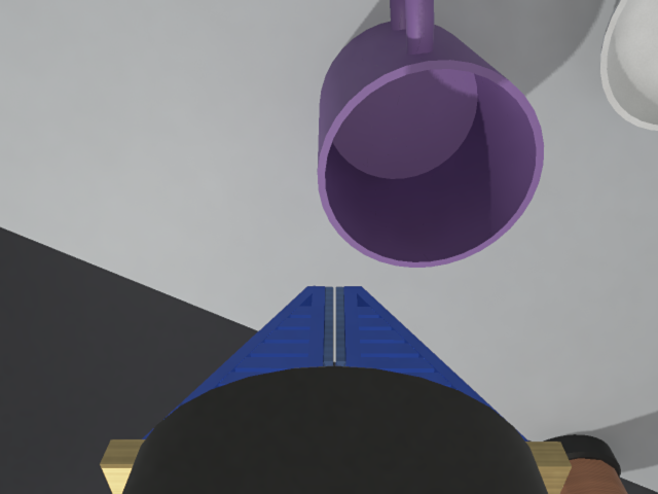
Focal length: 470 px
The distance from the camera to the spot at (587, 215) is 30.2 cm.
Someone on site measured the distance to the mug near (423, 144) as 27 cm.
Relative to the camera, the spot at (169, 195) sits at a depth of 29.1 cm.
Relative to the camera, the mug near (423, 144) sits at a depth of 27 cm.
